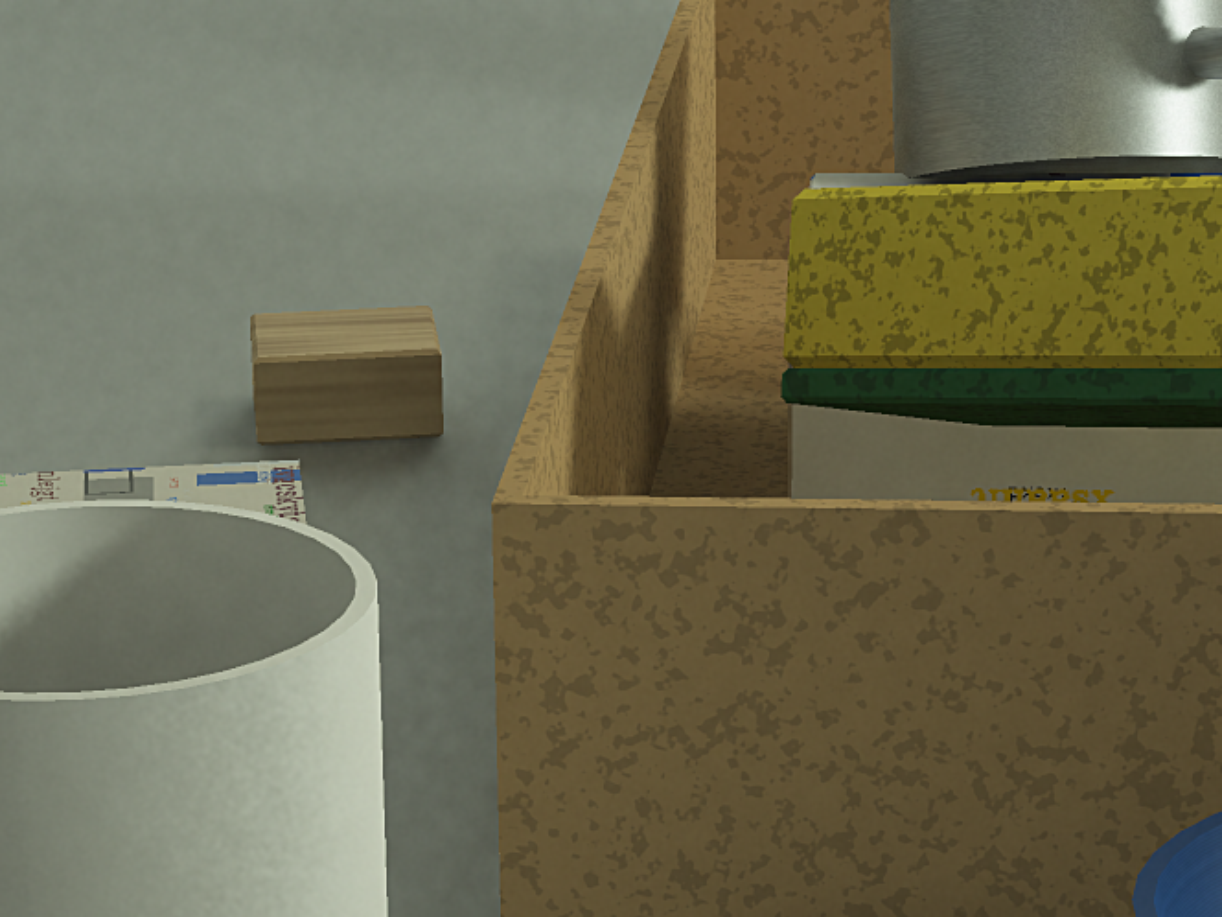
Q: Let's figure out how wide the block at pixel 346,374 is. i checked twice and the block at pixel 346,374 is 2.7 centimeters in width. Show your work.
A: Actual span = 2.7 cm (your figure)
No estimate is needed, so the answer is 2.7 cm.
